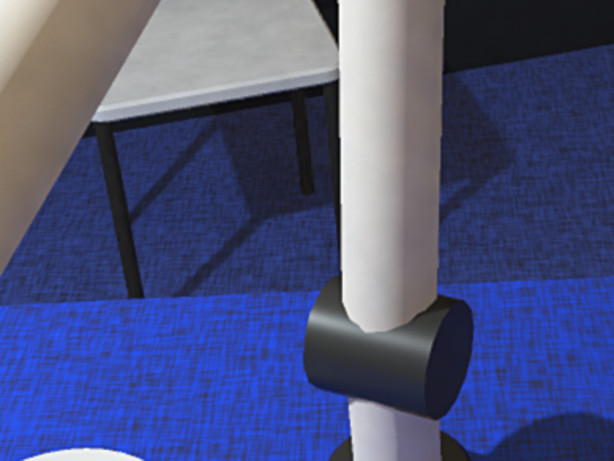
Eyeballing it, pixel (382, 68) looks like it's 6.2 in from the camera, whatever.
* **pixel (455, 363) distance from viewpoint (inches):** 33.1
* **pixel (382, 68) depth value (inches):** 29.3
